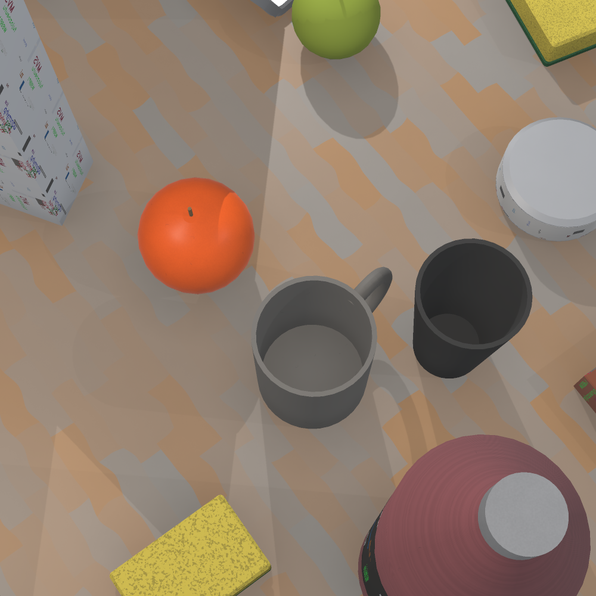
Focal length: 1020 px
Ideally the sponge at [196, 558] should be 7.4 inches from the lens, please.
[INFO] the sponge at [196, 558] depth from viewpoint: 25.2 inches
